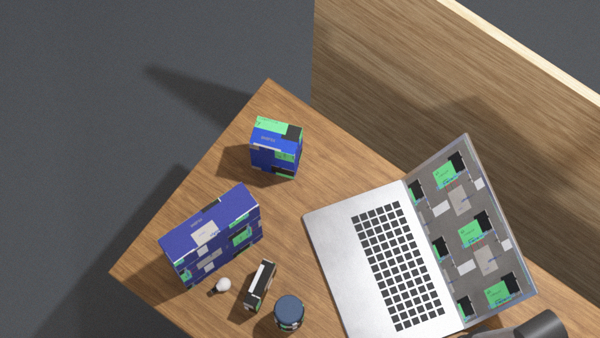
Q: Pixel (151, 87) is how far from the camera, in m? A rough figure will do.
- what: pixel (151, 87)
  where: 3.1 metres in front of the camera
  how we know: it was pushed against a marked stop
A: 3.1 metres
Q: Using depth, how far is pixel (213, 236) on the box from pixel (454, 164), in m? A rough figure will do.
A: 0.6 metres
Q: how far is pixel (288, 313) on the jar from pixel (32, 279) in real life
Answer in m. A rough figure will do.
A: 1.2 metres
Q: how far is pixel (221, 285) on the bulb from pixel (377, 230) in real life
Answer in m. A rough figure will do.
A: 0.4 metres
